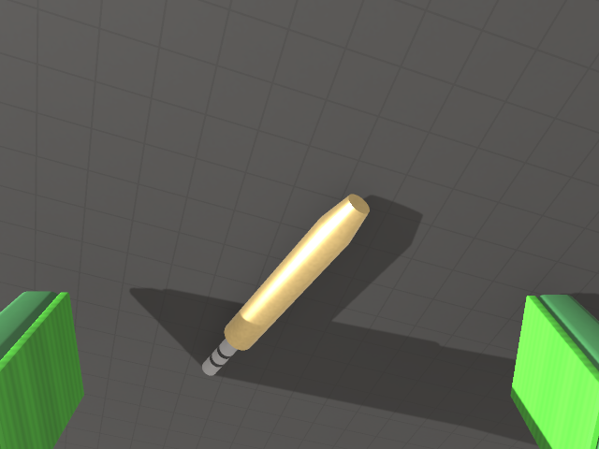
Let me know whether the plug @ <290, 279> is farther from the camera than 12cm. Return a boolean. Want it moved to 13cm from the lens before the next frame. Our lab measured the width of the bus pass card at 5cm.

false

